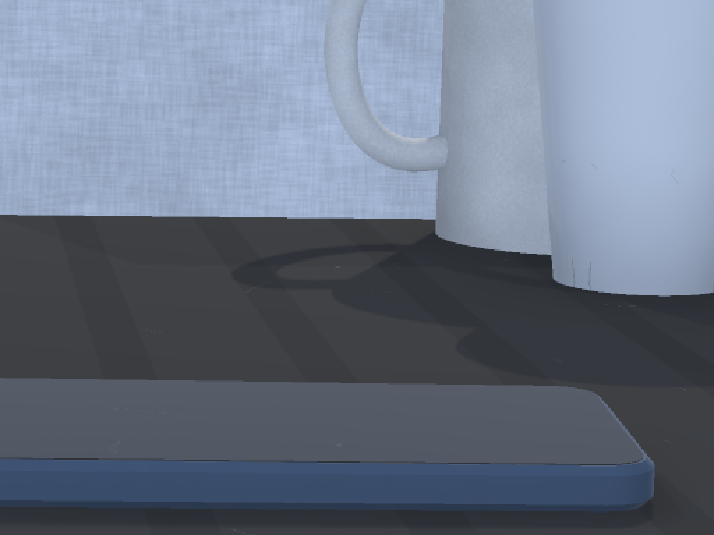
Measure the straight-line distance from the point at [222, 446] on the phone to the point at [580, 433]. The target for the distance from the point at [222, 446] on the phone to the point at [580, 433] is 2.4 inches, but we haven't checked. 2.6 inches.
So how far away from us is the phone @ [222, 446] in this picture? 17.3 inches.
